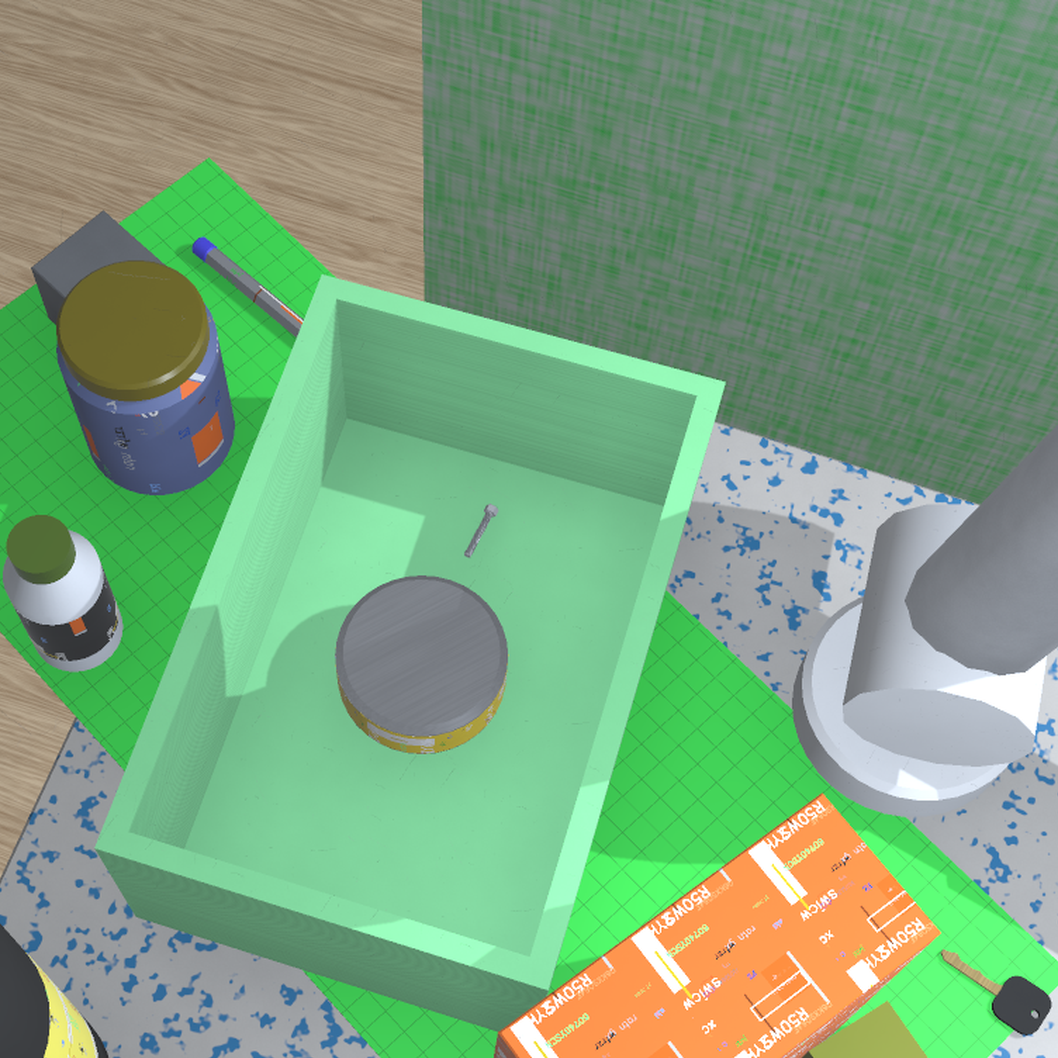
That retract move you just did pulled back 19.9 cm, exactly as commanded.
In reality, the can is 8.3 cm wide.
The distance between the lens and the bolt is 97.3 cm.
